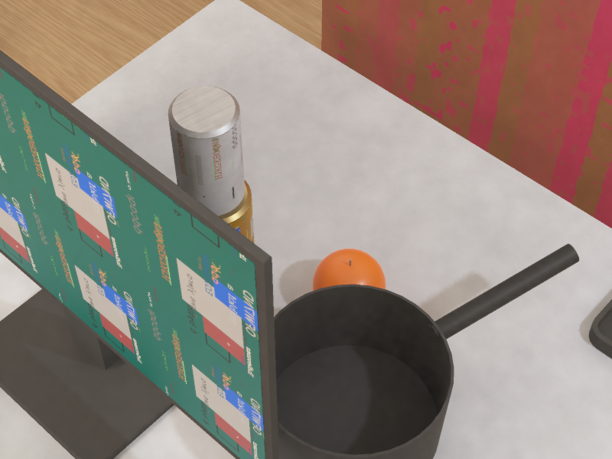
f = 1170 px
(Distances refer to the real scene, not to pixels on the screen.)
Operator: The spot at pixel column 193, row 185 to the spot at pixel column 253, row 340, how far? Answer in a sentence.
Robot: My estimate is 0.253 m.
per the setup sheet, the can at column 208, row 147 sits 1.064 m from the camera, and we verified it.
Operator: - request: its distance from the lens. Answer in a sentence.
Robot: The answer is 1.064 m.
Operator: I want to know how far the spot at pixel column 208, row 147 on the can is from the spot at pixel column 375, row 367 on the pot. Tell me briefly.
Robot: Straight line: 0.365 m.
